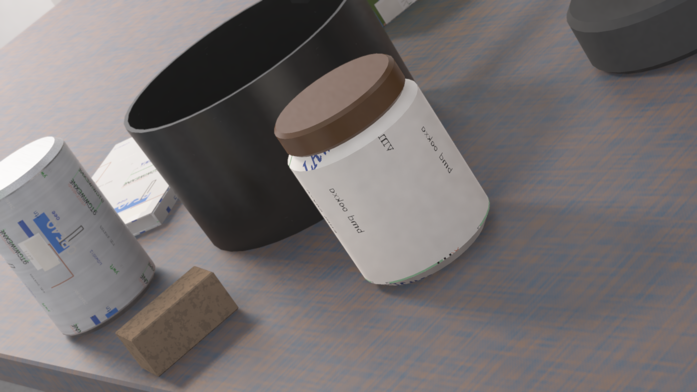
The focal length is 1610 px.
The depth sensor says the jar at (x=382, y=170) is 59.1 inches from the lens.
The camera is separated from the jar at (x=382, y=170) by 59.1 inches.
